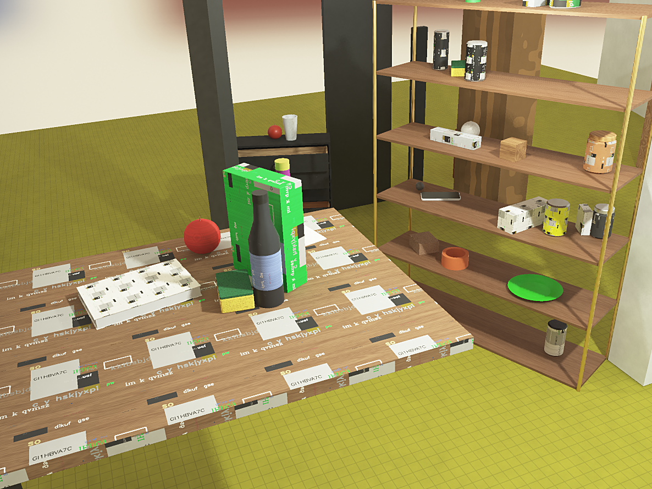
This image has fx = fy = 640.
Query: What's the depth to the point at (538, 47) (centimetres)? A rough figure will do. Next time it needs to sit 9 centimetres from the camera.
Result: 293 centimetres.
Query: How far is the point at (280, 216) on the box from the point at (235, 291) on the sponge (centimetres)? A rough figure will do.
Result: 17 centimetres.
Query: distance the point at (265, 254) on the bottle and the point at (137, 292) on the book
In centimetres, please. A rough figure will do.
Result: 28 centimetres.
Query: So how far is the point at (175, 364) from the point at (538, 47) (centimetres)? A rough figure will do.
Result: 248 centimetres.
